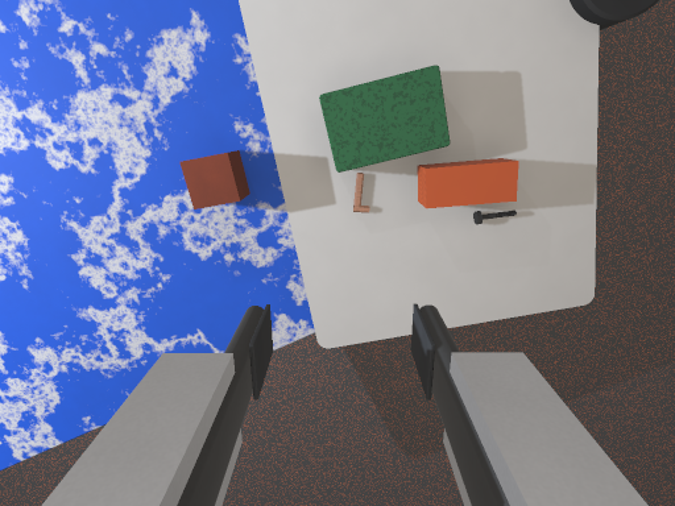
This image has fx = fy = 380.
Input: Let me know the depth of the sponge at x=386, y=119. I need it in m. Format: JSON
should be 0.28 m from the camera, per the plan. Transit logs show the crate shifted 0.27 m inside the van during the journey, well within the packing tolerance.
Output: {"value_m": 0.355}
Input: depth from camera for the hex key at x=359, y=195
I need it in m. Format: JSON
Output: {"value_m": 0.407}
